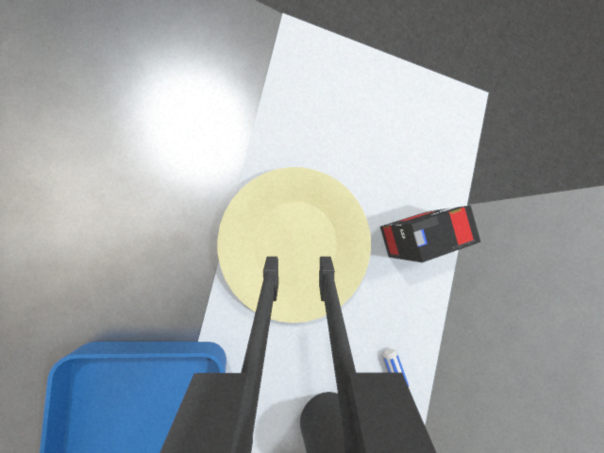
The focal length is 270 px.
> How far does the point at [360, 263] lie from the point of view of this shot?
It's roughly 13.8 in from the lens.
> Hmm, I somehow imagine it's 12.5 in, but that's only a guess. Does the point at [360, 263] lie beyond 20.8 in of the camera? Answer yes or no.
no
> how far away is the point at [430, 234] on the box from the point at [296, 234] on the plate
Looks like 6.2 in.
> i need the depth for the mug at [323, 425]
The mug at [323, 425] sits about 11.8 in away.
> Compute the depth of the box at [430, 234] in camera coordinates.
Estimated at 11.9 in.
